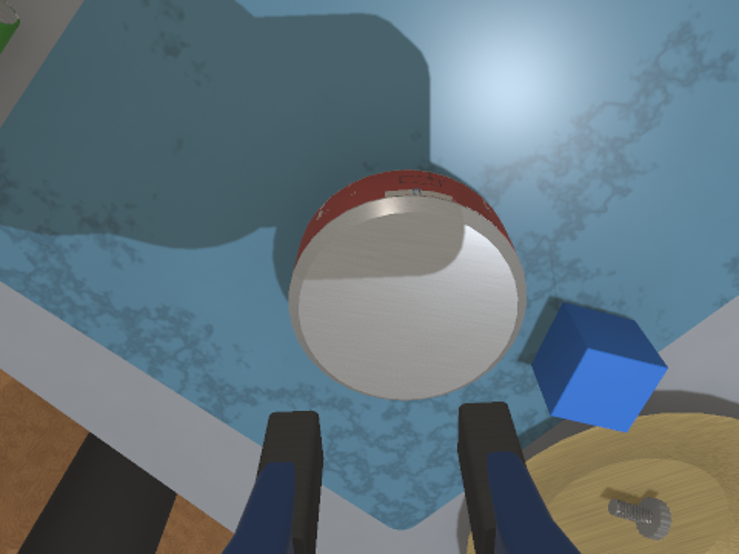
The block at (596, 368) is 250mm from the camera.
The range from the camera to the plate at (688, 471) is 324mm.
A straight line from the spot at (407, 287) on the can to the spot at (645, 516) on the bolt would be 207mm long.
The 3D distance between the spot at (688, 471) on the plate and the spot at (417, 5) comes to 280mm.
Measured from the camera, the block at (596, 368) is 250mm away.
